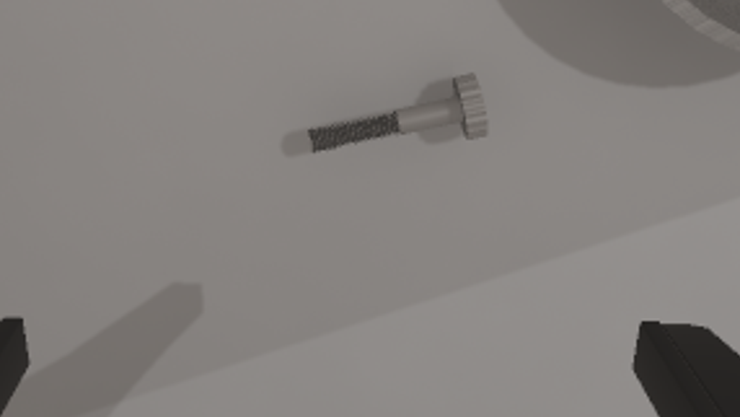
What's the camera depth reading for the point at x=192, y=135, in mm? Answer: approx. 186 mm
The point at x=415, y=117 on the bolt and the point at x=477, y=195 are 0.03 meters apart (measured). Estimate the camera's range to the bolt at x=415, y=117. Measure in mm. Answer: approx. 177 mm
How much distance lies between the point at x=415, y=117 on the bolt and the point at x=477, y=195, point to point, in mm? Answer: 30 mm
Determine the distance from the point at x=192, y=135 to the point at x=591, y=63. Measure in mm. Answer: approx. 94 mm
